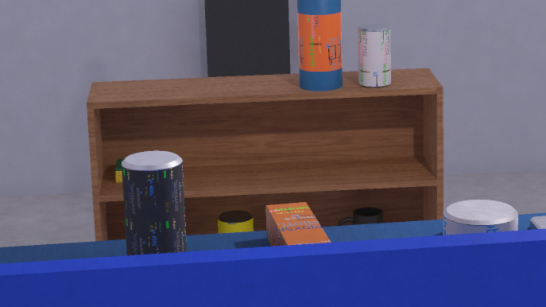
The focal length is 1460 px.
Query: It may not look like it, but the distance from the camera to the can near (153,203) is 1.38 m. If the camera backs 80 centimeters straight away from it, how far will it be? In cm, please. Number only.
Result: 218
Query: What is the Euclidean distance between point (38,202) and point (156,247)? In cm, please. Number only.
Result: 297
